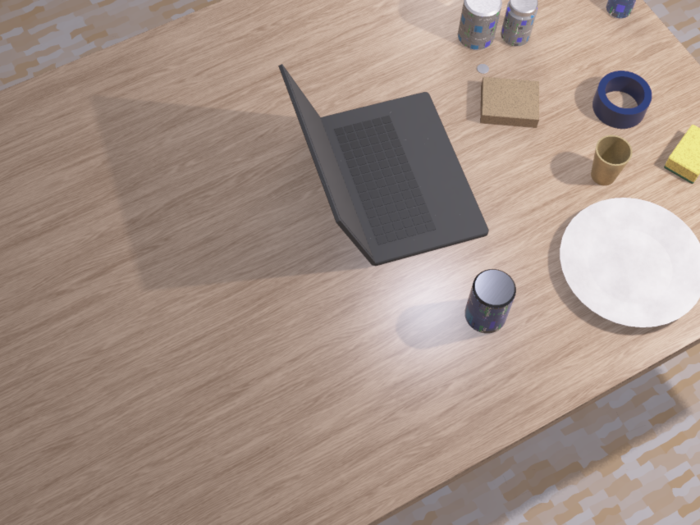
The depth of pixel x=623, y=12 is 7.6 feet.
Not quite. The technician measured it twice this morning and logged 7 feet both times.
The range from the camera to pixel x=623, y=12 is 7 feet.
